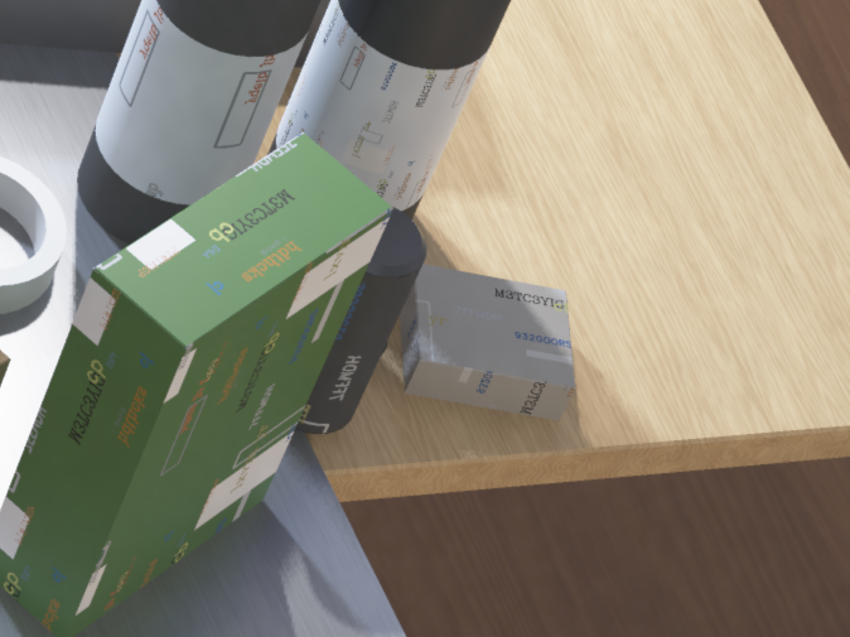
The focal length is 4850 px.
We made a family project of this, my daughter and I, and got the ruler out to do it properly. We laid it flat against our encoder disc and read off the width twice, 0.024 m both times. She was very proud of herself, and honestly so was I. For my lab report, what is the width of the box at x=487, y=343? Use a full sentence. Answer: The width of the box at x=487, y=343 is 0.09 m.
